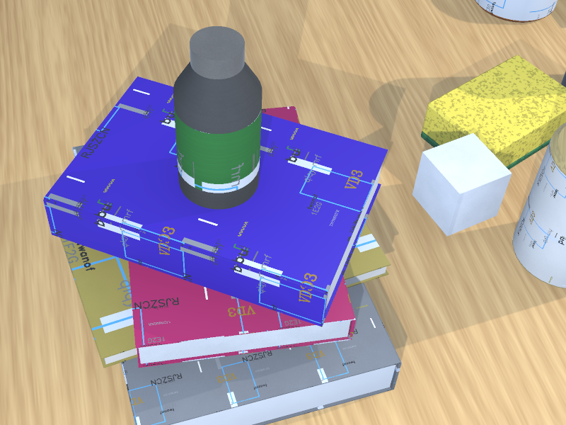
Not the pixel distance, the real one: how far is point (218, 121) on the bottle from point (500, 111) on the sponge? 31.4 cm.
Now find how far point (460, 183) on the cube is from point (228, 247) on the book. 20.8 cm.
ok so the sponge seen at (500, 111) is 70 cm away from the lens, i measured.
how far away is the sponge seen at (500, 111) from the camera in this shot 70 cm.
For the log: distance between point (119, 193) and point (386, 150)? 17.7 cm.
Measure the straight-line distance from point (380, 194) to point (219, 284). 20.8 cm.
